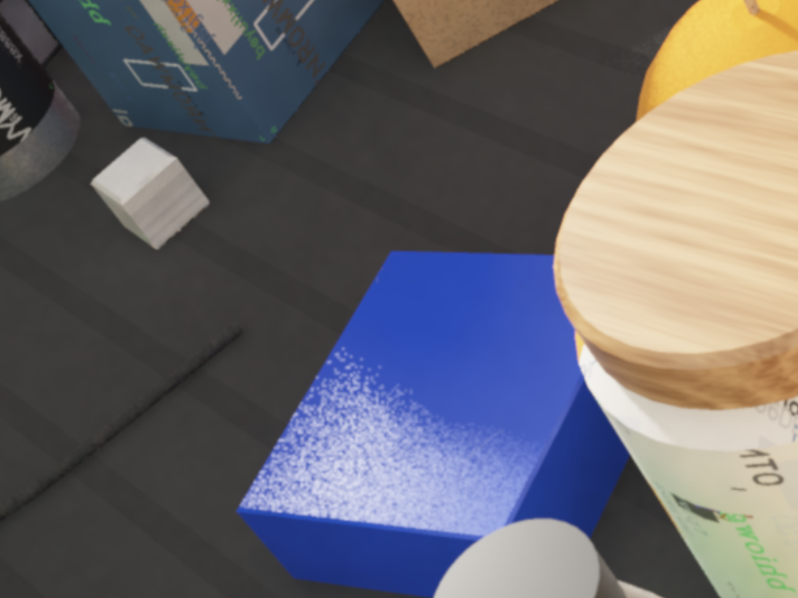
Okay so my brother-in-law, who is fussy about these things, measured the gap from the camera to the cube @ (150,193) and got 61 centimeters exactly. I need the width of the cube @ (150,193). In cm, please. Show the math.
Depth ≈ 61.0 cm (your figure)
Edge pixels: (119, 220), (181, 166)
Span in pixels = sqrt((181 - 119)^2 + (220 - 166)^2) = 82 px
Focal length ≈ 2070 px
True span = depth * span in pixels / focal length = 61.0 * 82 / 2070 = 2.4 cm
